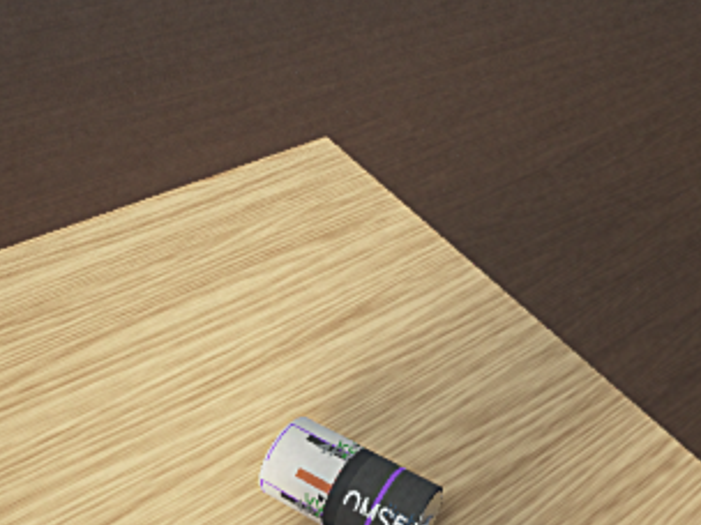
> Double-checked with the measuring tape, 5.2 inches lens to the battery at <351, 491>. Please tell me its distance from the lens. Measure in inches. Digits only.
5.2
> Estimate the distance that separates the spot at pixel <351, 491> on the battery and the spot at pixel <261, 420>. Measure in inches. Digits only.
1.8
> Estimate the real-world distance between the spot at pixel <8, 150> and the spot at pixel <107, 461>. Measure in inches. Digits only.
55.3
